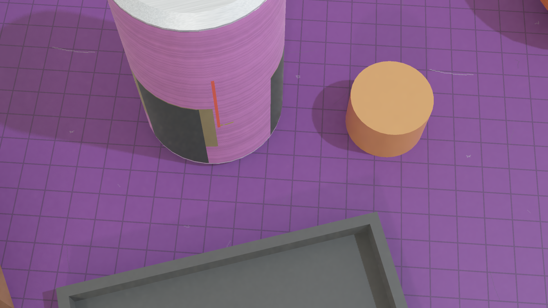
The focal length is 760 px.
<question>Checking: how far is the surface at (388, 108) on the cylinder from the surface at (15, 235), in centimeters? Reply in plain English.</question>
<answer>Measured in 3D, the distance from the surface at (388, 108) on the cylinder to the surface at (15, 235) is 18 centimeters.</answer>
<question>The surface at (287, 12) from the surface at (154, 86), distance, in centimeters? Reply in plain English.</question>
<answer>Taking depth into account, the surface at (287, 12) and the surface at (154, 86) are 12 centimeters apart.</answer>
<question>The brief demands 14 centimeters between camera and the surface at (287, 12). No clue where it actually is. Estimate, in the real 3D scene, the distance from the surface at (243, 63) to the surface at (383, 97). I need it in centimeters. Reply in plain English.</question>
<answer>The Euclidean distance from the surface at (243, 63) to the surface at (383, 97) measures 9 centimeters.</answer>
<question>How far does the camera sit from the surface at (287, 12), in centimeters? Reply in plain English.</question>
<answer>The surface at (287, 12) sits 39 centimeters from the camera.</answer>
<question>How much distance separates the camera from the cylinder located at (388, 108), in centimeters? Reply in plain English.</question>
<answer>Along the camera's viewing axis, the cylinder located at (388, 108) is 34 centimeters out.</answer>
